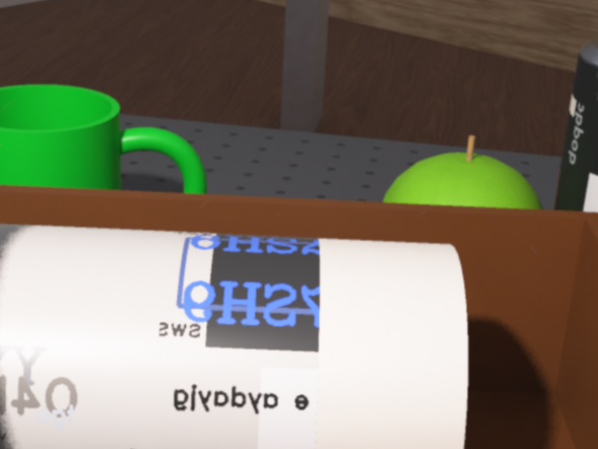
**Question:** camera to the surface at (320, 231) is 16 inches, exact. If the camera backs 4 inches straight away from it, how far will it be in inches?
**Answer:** 20 inches

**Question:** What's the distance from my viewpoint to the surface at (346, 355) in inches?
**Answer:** 12 inches

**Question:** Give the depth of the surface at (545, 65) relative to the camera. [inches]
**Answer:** 134 inches

